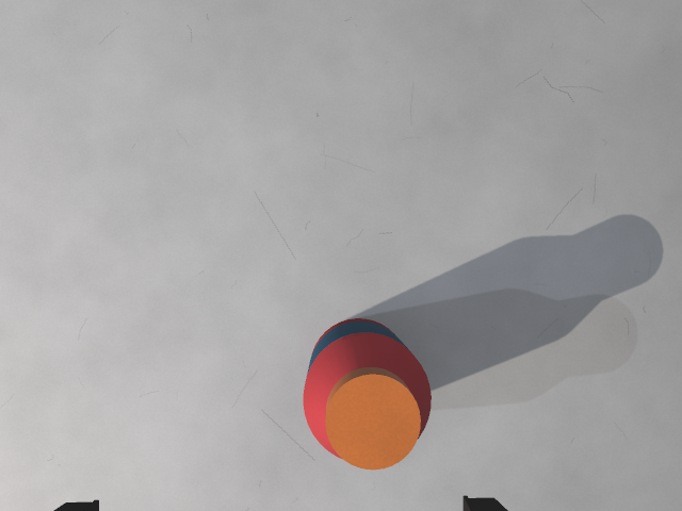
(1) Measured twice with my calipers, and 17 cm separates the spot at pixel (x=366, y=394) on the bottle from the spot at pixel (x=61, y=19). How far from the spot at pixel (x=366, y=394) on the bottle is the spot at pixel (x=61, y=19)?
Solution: 17 cm
